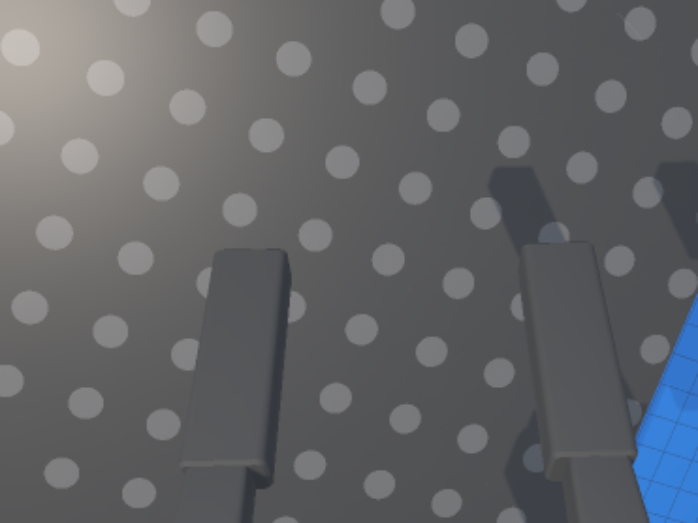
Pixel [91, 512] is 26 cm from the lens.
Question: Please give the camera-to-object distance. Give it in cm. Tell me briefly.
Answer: Depth: 26 cm.

